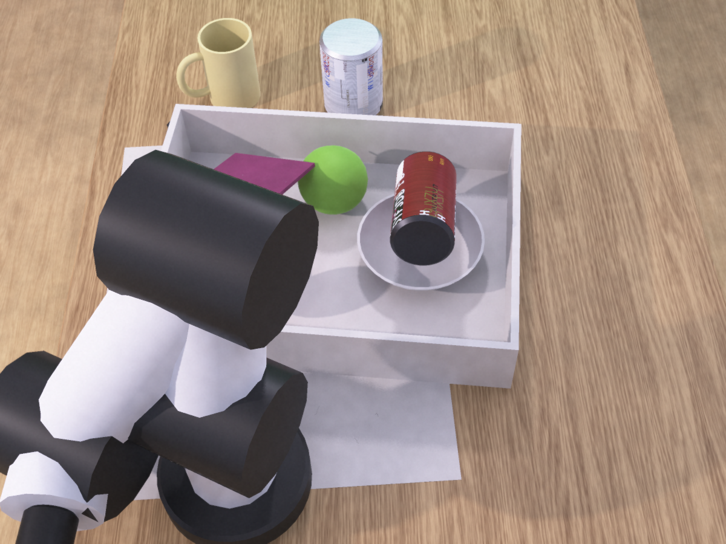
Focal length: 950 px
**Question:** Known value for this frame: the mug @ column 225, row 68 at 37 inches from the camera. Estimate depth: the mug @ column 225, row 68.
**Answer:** 37 inches

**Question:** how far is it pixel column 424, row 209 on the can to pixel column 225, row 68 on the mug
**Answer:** 11.3 inches

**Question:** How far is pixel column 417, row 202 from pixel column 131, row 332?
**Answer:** 12.2 inches

